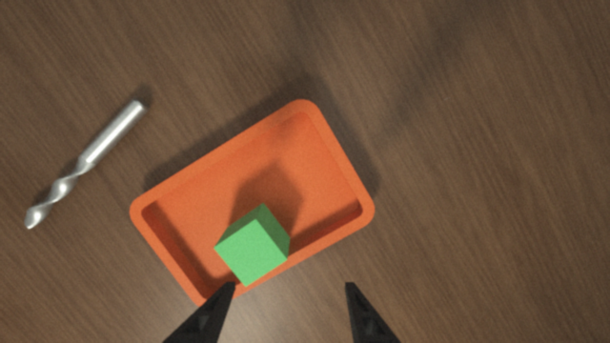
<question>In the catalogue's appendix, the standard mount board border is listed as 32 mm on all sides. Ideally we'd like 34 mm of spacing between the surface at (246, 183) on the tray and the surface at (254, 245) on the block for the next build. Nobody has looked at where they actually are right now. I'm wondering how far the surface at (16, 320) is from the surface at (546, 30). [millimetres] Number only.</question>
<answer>425</answer>
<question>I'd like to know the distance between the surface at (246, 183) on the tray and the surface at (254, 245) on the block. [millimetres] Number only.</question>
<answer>45</answer>
